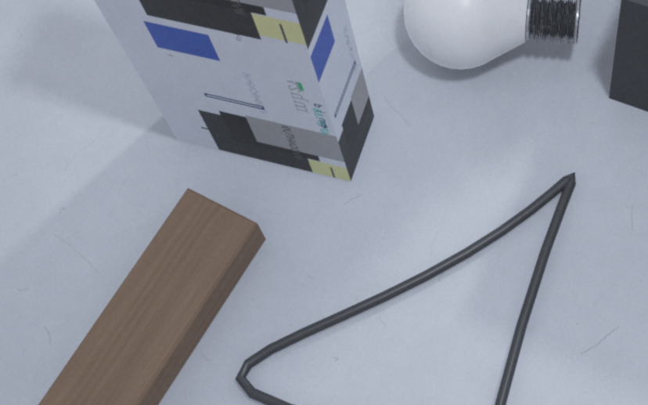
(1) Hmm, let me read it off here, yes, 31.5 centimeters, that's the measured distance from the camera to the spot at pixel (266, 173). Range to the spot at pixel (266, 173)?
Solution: 31.5 centimeters
